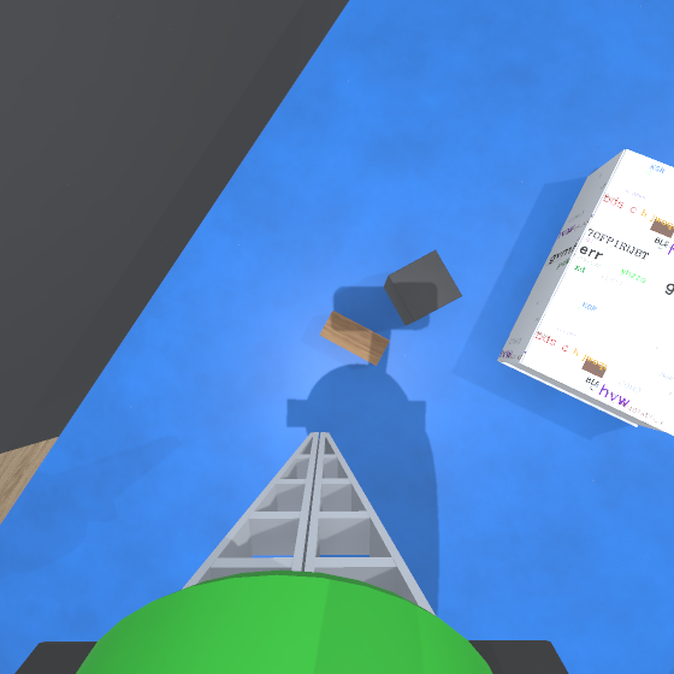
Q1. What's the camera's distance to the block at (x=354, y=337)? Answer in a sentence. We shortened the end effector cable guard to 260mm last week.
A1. The depth of the block at (x=354, y=337) is 244mm.

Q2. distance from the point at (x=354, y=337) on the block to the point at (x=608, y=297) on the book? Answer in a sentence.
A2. A straight line from the point at (x=354, y=337) on the block to the point at (x=608, y=297) on the book would be 195mm long.

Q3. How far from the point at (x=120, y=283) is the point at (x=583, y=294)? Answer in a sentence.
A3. As the crow flies, the point at (x=583, y=294) to the point at (x=120, y=283) is 791mm.

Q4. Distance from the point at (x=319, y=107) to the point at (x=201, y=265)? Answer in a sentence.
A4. The point at (x=201, y=265) and the point at (x=319, y=107) are 192mm apart.

